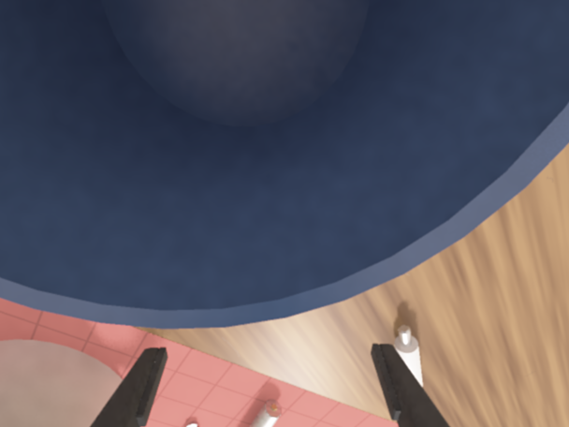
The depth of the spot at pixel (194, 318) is 39 mm.
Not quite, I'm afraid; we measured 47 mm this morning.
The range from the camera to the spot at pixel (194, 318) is 47 mm.
